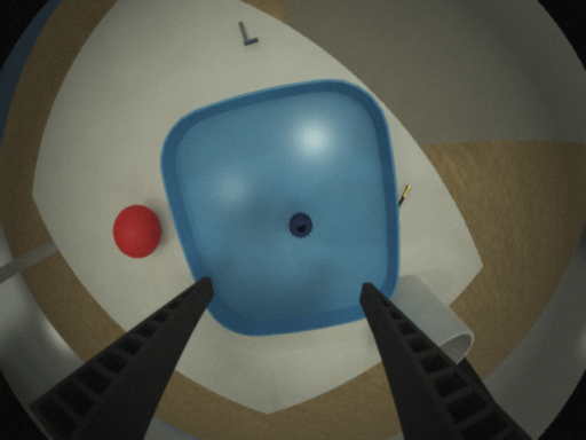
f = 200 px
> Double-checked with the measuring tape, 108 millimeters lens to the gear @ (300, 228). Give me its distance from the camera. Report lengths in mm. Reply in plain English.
108 millimeters.
